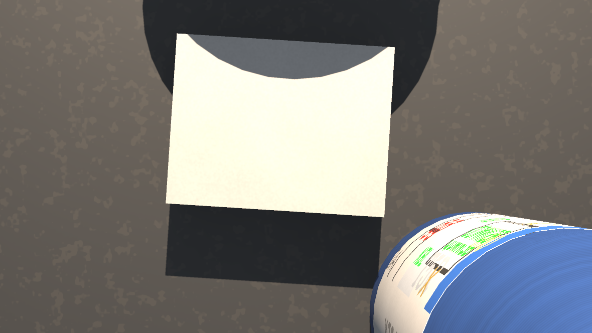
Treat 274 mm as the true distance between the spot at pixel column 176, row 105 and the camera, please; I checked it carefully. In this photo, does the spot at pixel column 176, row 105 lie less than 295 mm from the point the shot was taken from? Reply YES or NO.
YES.
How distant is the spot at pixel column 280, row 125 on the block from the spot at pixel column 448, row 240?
58 mm.
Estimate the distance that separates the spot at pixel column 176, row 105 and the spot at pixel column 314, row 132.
35 mm.
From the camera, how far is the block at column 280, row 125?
274 mm.
